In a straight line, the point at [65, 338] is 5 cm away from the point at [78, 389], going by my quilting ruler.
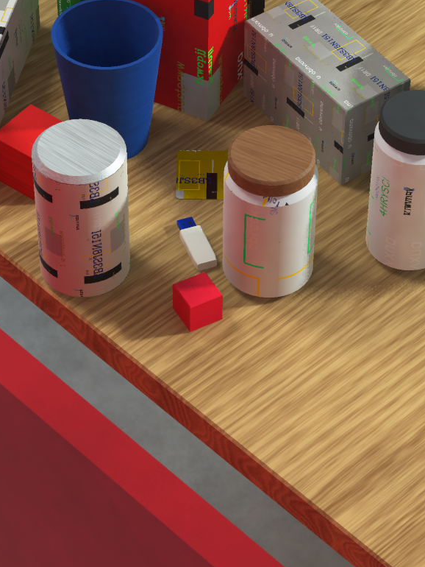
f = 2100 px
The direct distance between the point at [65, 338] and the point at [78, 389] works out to 5 cm.
